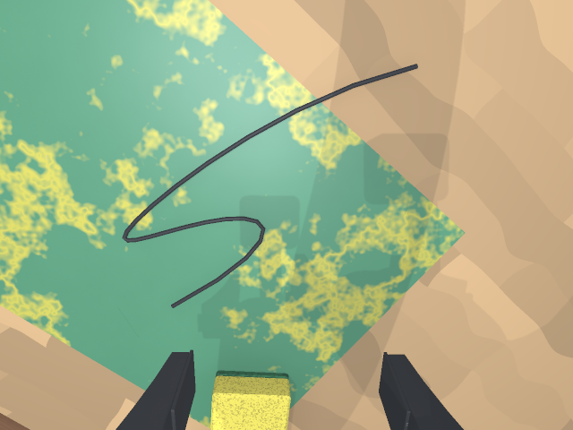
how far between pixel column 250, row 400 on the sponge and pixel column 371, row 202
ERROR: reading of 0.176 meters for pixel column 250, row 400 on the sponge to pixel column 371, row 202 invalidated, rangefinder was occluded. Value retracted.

About 0.191 meters

